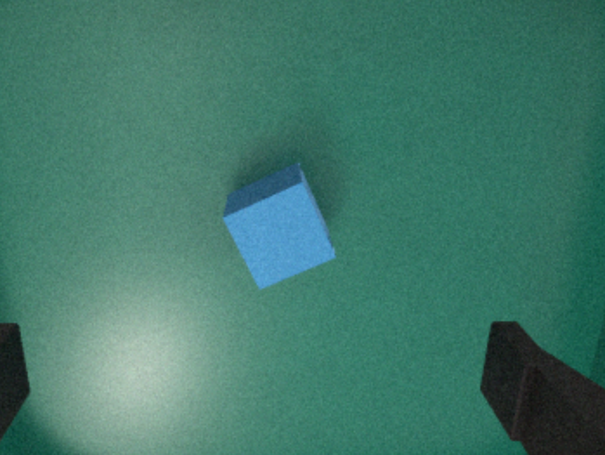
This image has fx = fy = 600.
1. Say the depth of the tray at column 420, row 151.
Roughly 9.7 inches.
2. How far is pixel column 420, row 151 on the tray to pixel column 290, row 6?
About 2.9 inches.
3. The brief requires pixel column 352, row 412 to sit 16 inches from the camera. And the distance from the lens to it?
11.2 inches from the camera.
